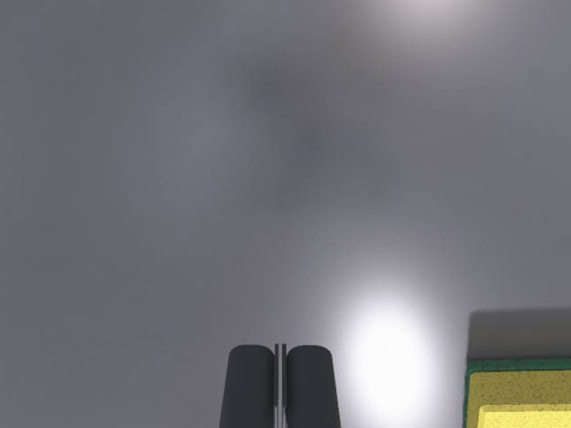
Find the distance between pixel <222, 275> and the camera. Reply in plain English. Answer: Somewhere near 22.5 cm.
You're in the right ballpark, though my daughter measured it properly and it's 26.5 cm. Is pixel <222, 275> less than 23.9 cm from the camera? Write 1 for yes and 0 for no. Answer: 0
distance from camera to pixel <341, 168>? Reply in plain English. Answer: The depth is 22.7 cm.
